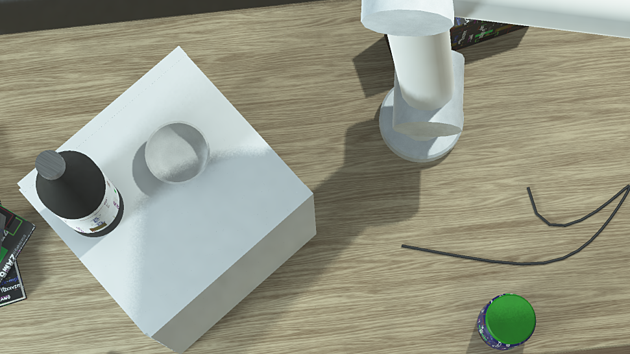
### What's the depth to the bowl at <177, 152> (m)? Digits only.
1.8

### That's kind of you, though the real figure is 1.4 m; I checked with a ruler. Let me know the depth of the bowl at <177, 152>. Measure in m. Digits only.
1.4

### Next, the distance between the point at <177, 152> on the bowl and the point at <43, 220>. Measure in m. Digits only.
0.3

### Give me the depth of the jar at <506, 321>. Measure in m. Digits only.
1.6

